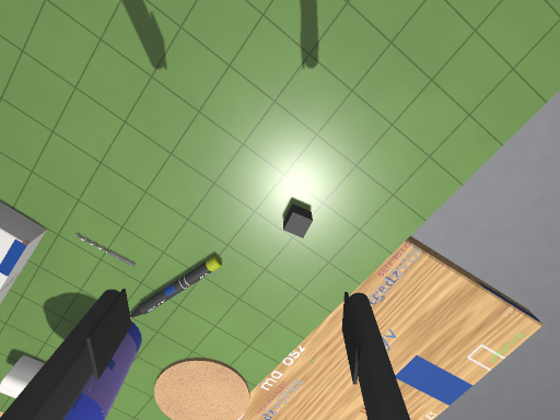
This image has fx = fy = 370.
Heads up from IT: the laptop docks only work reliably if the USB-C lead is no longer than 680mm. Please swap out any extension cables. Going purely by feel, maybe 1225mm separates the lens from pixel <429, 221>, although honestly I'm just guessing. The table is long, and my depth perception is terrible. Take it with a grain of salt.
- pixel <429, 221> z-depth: 1293mm
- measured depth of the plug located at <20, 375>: 364mm
